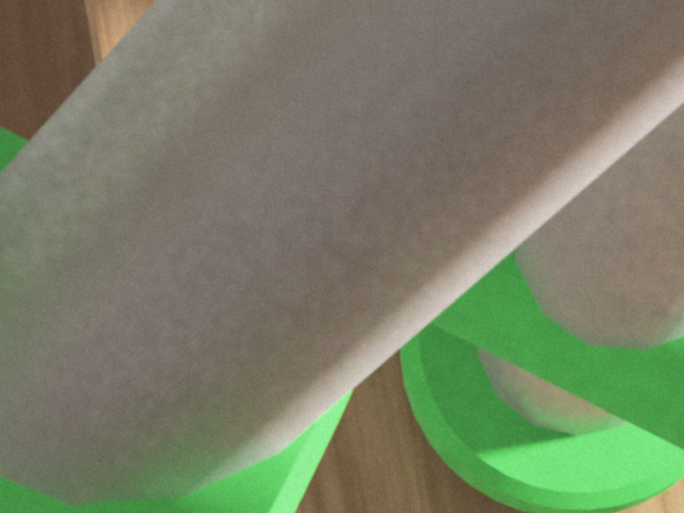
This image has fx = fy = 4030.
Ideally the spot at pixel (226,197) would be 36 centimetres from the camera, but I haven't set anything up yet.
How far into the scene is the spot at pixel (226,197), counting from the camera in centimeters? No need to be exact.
47 centimetres.

